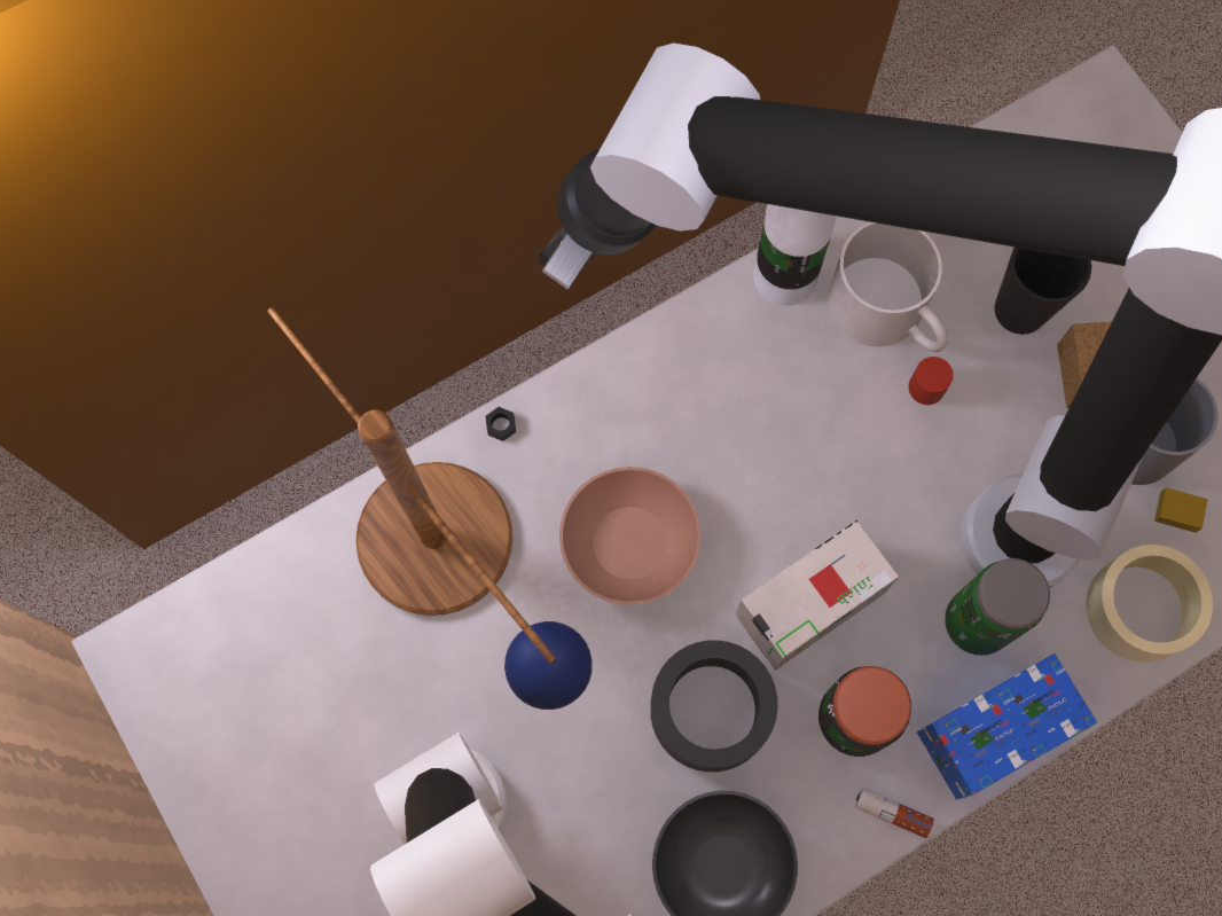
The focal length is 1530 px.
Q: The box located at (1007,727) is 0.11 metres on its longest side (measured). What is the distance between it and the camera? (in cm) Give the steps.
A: Actual size = 11.0 cm, as given
Edge pixels: (938, 767), (1075, 687)
Size in pixels = √((1075 - 938)² + (767 - 687)²) = 159 px
Distance = focal length · actual size / size in pixels = 1530 · 11.0 / 159 = 105.8 cm
